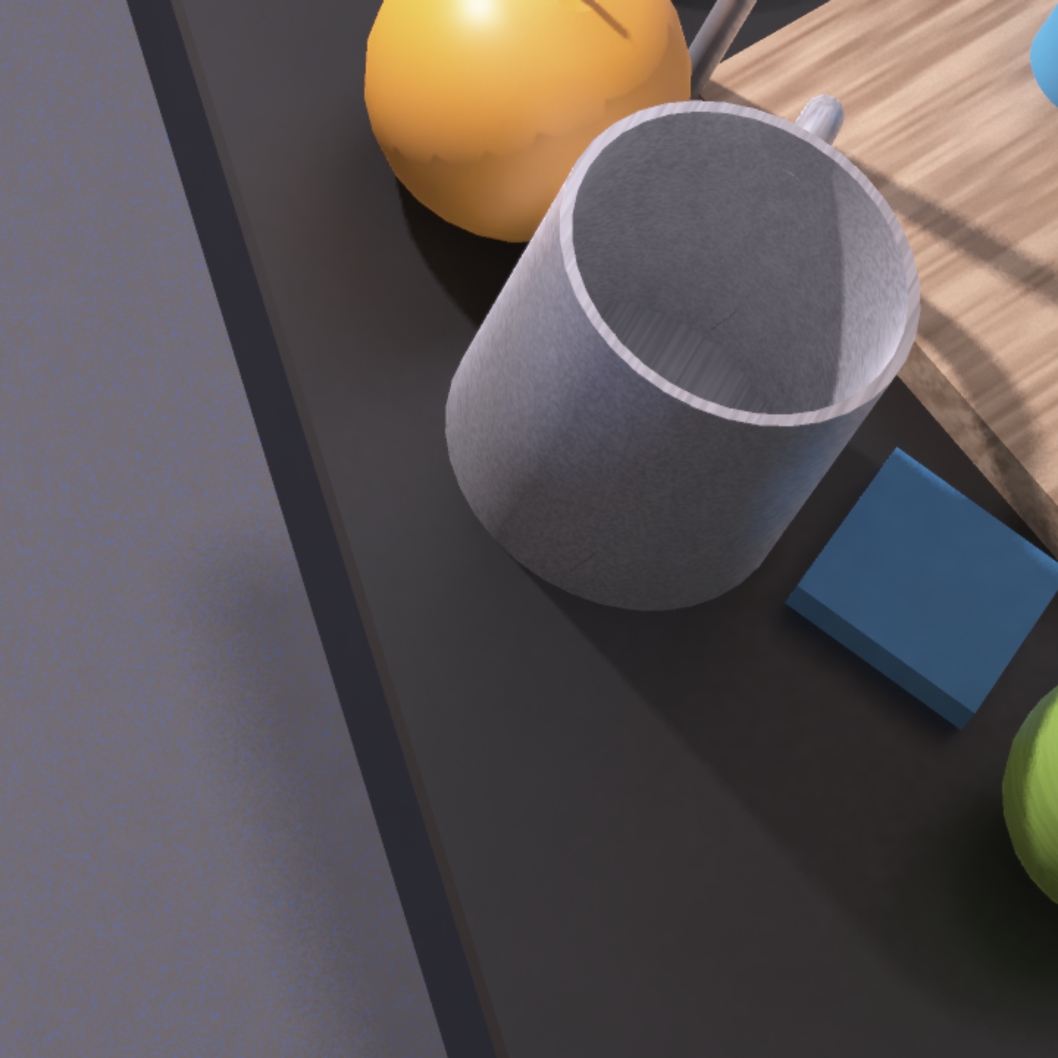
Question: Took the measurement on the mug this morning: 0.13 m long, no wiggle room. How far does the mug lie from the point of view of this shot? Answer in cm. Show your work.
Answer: Real size = 13.0 cm (as stated)
Endpoints: (523, 565), (844, 117)
Apparent size = √((844 - 523)² + (565 - 117)²) = 551 px
Focal length ≈ 5120 px
Depth = focal length · real size / apparent size = 5120 · 13.0 / 551 = 120.8 cm
